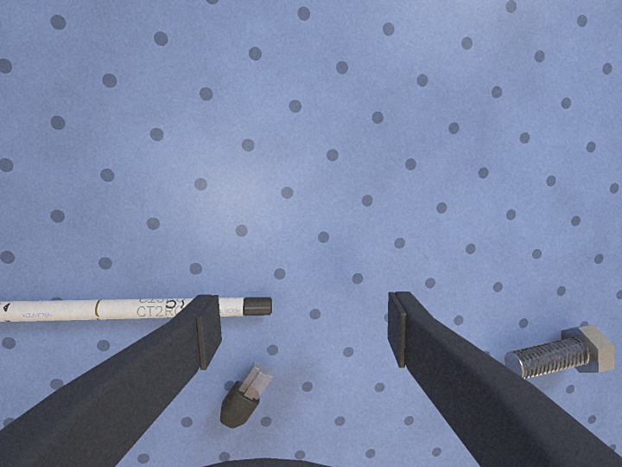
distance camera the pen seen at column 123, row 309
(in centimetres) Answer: around 17.2 cm
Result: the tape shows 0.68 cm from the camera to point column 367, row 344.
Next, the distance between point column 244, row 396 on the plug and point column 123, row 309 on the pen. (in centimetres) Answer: around 7.4 cm
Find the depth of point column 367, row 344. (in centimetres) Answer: About 20.4 cm, going by the photo. Is 0.68 cm a typo?
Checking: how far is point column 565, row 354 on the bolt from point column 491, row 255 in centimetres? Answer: around 6.8 cm
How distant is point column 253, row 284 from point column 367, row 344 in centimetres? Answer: around 7.4 cm
